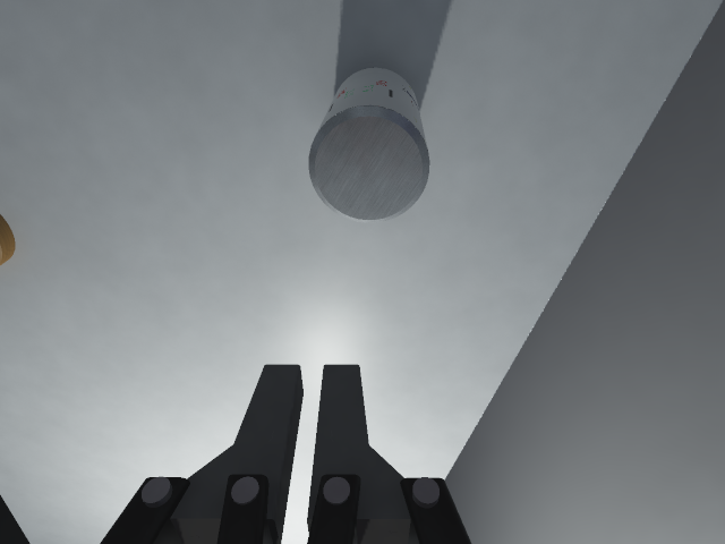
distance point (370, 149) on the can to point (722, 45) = 748 millimetres
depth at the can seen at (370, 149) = 217 millimetres
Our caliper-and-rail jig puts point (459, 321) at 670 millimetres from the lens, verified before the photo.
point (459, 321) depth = 670 millimetres
